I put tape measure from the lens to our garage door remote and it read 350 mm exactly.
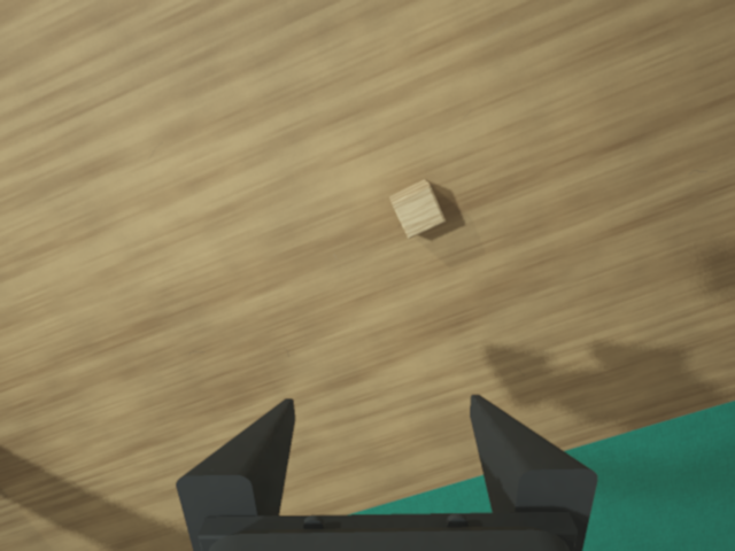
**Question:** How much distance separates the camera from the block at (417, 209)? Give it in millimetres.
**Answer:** around 252 mm

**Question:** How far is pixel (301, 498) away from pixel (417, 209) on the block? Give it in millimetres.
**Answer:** around 281 mm

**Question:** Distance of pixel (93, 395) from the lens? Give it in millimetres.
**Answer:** around 327 mm

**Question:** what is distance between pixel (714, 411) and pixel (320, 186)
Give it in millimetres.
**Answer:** around 1437 mm

